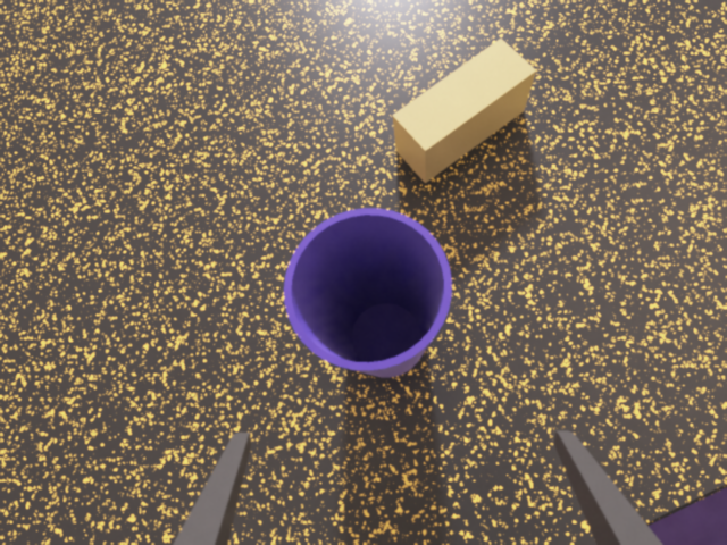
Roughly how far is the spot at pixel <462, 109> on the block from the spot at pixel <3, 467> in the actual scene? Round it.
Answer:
approx 14 inches
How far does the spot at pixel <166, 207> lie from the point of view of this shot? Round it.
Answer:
About 14 inches from the camera.
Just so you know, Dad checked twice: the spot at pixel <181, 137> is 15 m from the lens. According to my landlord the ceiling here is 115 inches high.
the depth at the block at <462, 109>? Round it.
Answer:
Around 12 inches.
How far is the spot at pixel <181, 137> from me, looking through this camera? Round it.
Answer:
That 15 m doesn't fit this picture. I'd estimate 15 inches.
